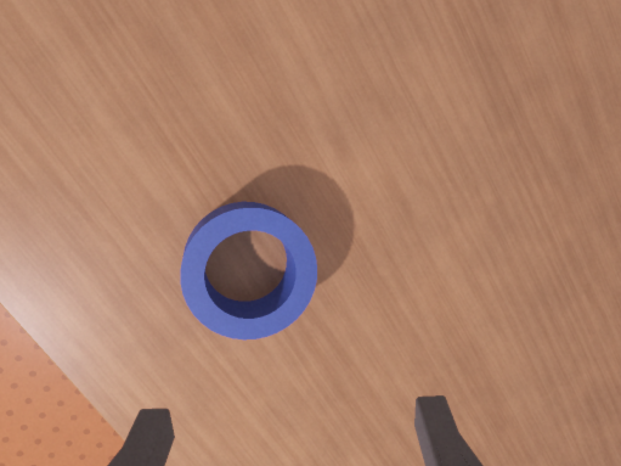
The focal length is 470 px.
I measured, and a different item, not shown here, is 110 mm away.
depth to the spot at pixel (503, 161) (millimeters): 476
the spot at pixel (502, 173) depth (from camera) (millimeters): 479
